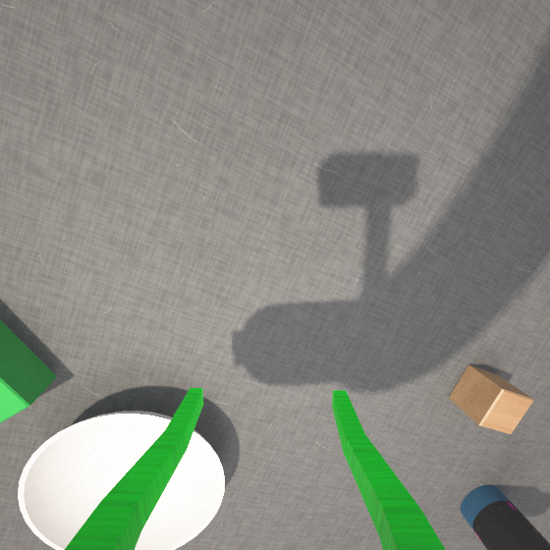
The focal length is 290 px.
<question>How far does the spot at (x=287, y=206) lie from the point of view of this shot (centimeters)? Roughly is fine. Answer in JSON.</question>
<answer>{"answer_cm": 18}</answer>
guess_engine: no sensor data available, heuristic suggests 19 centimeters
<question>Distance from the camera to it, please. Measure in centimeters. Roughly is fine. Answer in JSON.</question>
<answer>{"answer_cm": 18}</answer>
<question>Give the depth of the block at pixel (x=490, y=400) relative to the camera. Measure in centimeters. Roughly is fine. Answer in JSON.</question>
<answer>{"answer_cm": 21}</answer>
